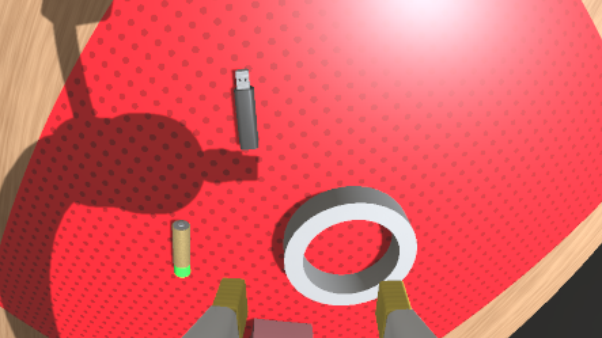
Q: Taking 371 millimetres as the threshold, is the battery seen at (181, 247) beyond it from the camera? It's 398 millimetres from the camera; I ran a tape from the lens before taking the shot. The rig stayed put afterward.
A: Yes.
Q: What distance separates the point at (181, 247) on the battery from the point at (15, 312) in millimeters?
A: Roughly 370 millimetres.
